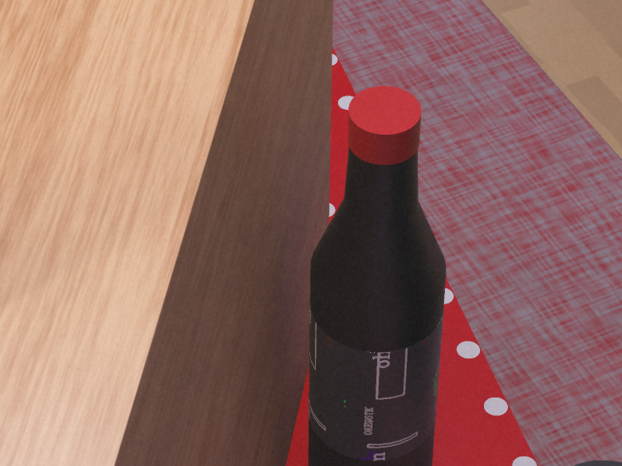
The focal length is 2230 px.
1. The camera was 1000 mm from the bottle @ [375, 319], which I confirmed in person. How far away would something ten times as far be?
10000 mm
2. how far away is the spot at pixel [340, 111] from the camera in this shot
~1310 mm
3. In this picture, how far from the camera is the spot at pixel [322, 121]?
~1090 mm
